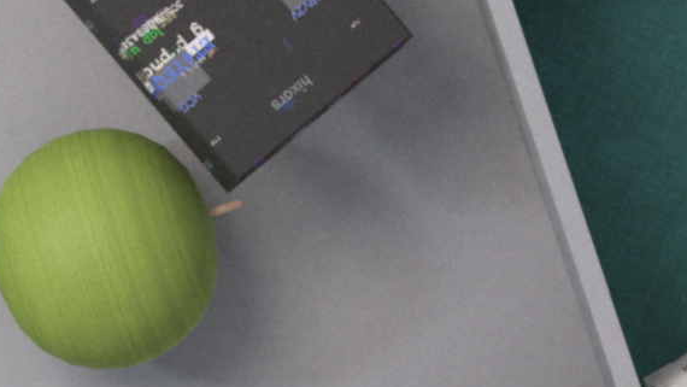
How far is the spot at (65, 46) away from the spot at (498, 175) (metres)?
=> 0.14
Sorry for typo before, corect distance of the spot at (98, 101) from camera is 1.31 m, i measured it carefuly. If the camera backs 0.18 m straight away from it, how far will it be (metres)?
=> 1.49
